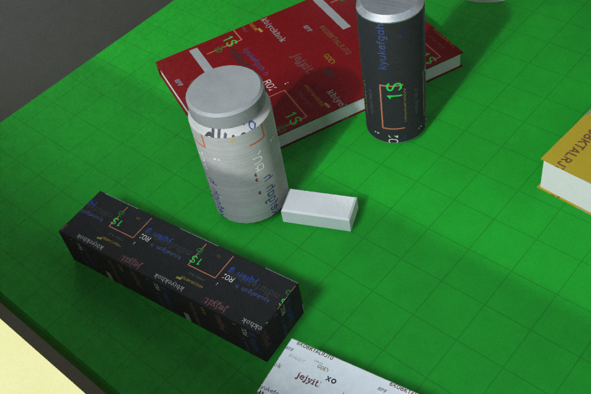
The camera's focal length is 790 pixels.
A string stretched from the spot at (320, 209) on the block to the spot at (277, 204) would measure 3.7 centimeters.
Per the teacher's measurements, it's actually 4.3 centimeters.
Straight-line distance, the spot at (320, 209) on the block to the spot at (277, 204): 4.3 centimeters.
